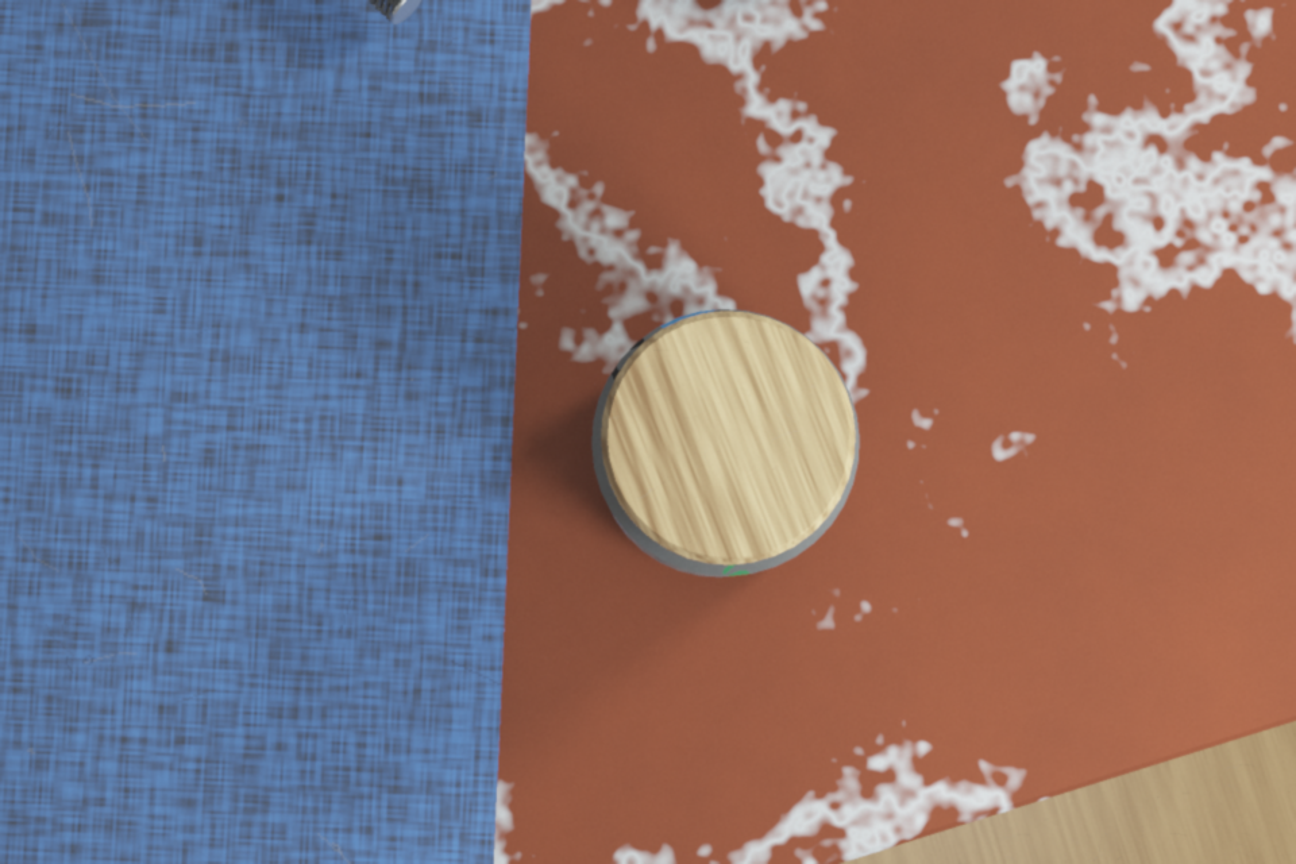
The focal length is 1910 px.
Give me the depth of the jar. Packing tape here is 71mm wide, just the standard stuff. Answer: 549mm
